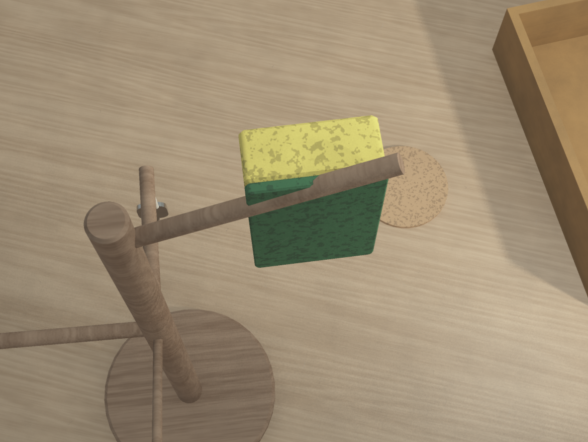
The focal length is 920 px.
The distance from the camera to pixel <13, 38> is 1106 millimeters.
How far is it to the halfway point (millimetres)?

That comes to 553 millimeters.

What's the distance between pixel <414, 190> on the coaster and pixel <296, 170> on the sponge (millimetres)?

As the crow flies, pixel <414, 190> on the coaster to pixel <296, 170> on the sponge is 543 millimeters.

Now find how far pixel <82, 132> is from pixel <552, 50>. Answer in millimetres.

The segment joining pixel <552, 50> and pixel <82, 132> has a length of 563 millimeters.

